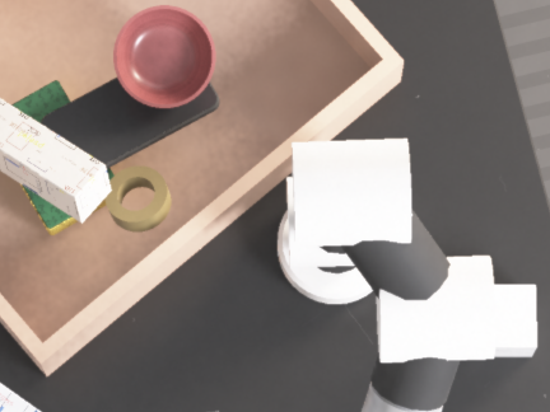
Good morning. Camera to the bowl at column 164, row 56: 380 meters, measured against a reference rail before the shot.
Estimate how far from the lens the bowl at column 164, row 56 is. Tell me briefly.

That 380 meters doesn't fit this picture. I'd estimate 2.73 meters.

